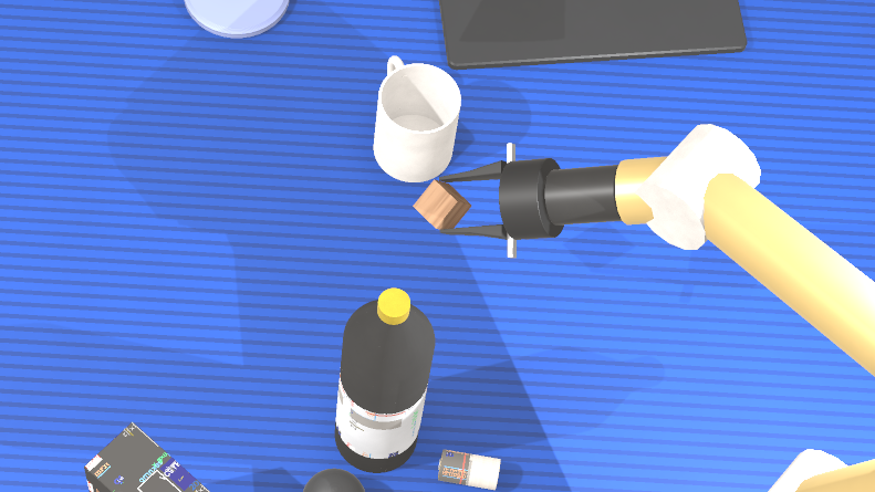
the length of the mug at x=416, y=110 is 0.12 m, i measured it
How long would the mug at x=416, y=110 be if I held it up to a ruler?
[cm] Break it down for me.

Real size ≈ 12.0 cm (given)
There's nothing to calculate: the length is 12.0 cm.
